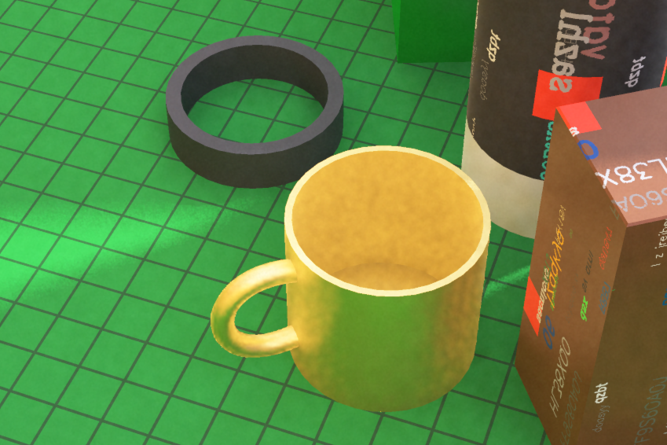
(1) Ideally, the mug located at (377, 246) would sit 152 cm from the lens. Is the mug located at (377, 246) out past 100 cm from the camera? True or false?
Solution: False
